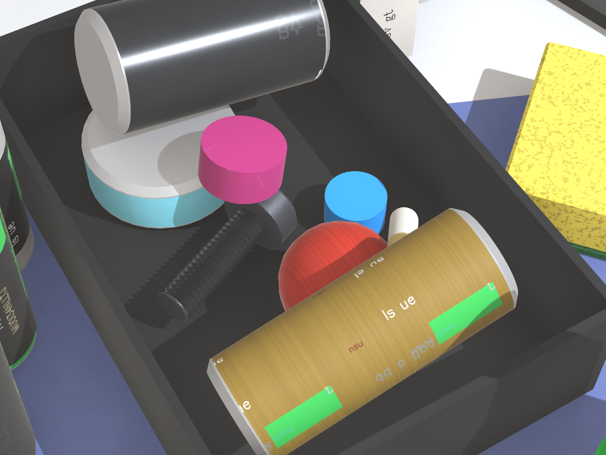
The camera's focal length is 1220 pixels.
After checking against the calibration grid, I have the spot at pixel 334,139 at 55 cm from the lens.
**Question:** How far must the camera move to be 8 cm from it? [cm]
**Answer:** 47 cm

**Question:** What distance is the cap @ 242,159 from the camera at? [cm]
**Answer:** 48.1 cm

